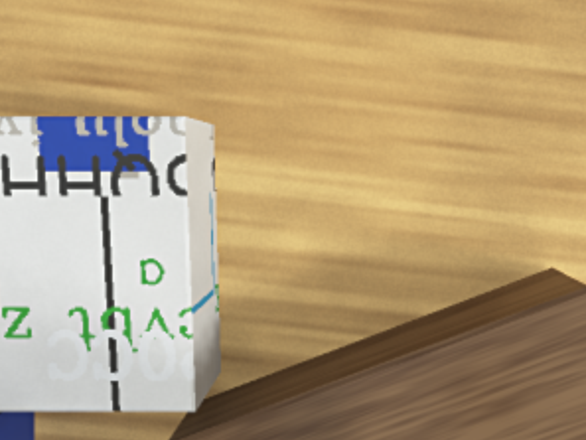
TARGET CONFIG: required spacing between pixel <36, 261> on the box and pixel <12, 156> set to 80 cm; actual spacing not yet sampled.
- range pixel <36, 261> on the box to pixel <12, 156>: 2.5 cm.
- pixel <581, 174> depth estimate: 18.1 cm.
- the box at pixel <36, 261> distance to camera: 16.2 cm.
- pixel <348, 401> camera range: 16 cm.
